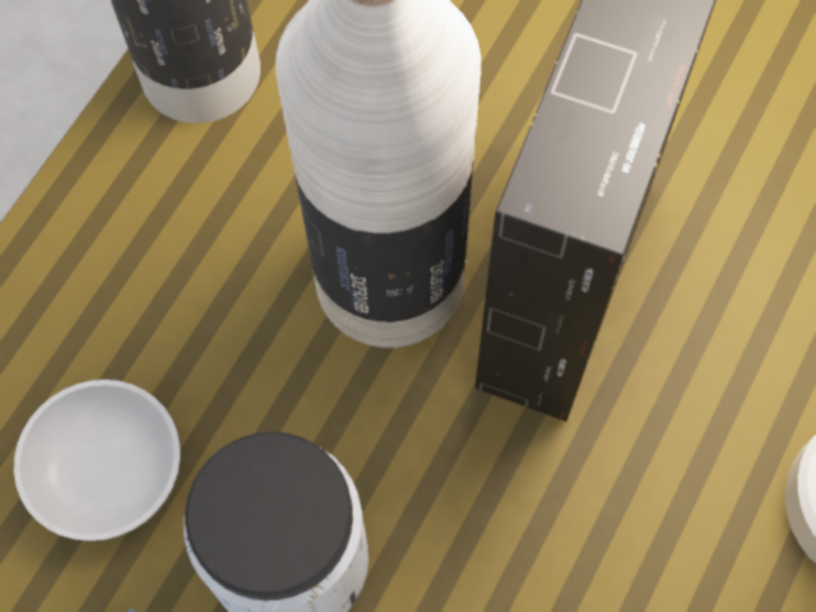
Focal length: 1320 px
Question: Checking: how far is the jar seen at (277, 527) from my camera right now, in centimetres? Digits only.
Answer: 61.2

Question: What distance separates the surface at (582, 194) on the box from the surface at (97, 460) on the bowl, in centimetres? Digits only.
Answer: 33.8

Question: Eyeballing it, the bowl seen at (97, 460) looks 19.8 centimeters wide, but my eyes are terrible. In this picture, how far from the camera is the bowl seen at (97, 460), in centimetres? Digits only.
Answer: 73.9

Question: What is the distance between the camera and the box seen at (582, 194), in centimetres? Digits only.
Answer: 54.8

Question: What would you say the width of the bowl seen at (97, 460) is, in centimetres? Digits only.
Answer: 8.9

